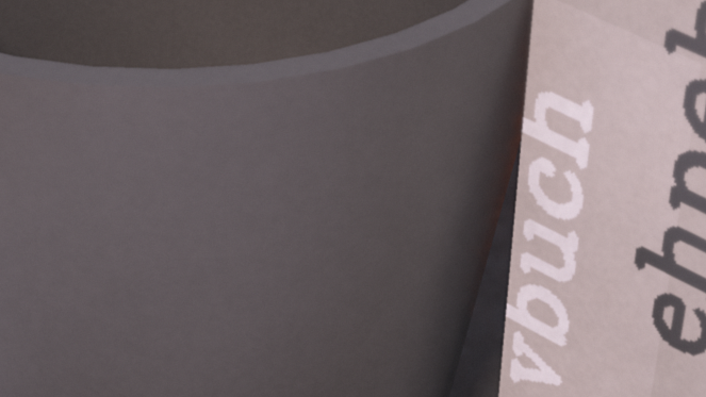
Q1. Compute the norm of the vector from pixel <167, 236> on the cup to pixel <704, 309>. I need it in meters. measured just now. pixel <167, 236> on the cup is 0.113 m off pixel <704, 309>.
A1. 0.113 m

